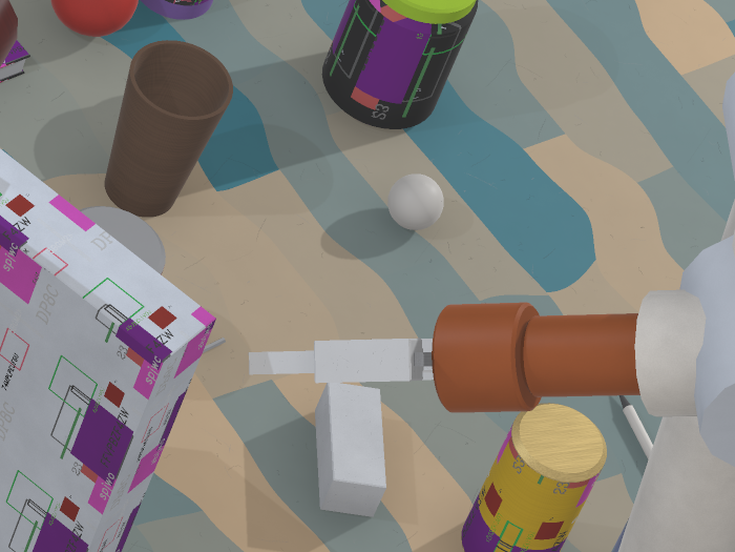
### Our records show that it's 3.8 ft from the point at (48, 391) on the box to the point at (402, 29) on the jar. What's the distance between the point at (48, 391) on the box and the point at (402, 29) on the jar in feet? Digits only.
3.8

